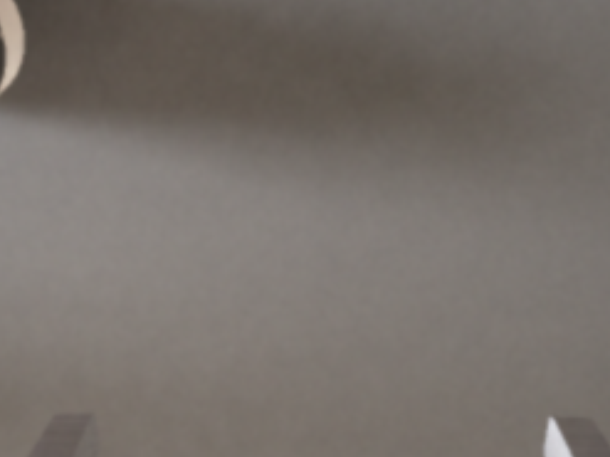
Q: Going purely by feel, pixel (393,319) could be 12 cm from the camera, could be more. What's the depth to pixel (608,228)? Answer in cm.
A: 25.2
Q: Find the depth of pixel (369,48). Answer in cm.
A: 22
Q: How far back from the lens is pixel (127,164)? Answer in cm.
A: 23.9
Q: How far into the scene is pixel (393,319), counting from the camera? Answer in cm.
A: 27.1
